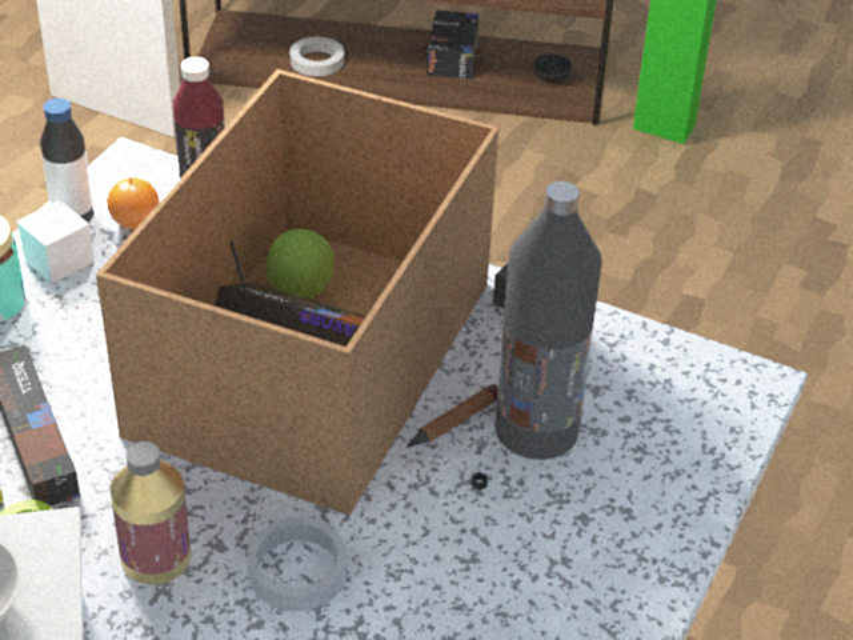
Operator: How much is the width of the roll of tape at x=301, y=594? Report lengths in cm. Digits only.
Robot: 9
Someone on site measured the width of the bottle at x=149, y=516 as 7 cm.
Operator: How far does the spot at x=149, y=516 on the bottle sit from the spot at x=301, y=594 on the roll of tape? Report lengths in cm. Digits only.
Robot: 17
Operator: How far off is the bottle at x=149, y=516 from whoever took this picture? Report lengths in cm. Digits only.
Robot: 157
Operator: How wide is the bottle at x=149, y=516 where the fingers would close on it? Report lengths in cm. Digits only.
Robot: 7
